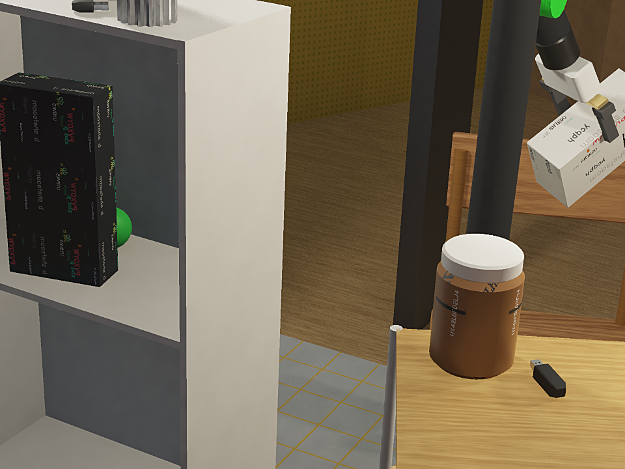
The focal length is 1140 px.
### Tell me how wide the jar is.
6.9cm

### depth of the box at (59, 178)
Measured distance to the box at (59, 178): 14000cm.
That 14000cm doesn't fit this picture. I'd estimate 103.4cm.

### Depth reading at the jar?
89.7cm

